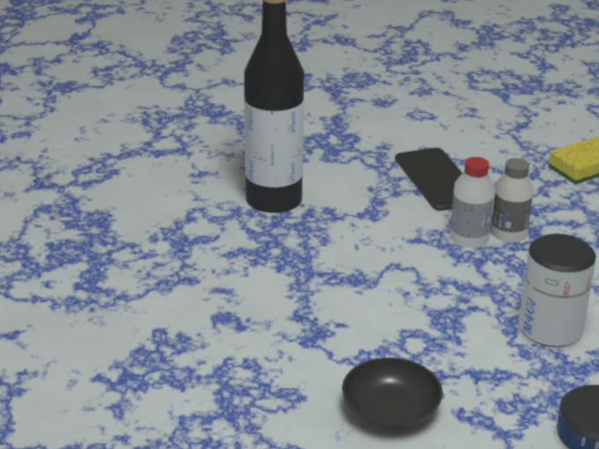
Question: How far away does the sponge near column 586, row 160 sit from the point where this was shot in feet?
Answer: 5.4

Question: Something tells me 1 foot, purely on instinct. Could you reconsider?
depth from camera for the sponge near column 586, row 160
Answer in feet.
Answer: 5.4

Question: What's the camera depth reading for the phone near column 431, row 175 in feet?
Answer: 5.4

